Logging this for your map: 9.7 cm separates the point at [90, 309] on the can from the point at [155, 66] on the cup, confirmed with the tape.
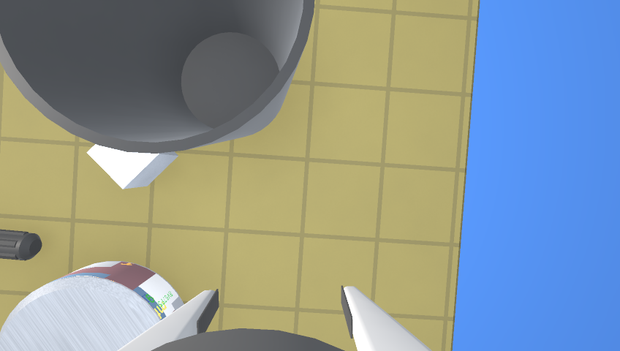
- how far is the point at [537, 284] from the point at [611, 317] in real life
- Approx. 22.3 cm
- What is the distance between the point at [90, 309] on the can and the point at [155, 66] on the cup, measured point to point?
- 9.7 cm
